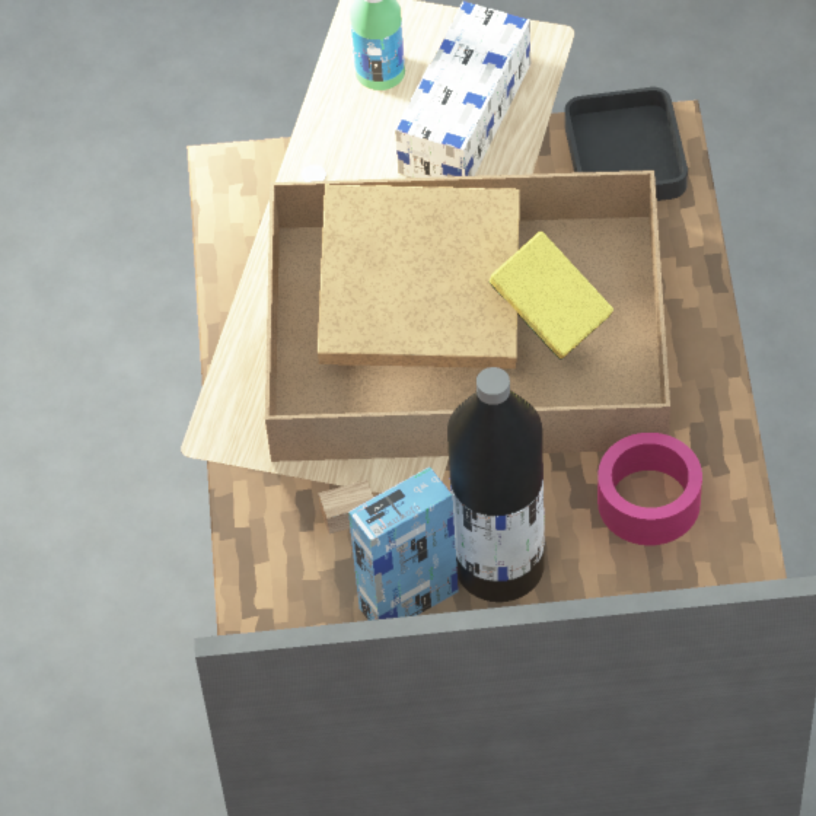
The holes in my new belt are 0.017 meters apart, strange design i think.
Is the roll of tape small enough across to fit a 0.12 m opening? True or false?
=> true
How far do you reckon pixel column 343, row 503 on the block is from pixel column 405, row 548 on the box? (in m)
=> 0.17 m
